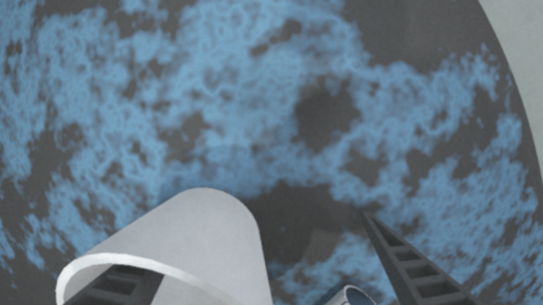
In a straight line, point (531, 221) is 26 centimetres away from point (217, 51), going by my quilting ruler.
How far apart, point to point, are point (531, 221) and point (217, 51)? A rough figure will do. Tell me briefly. Straight line: 26 centimetres.
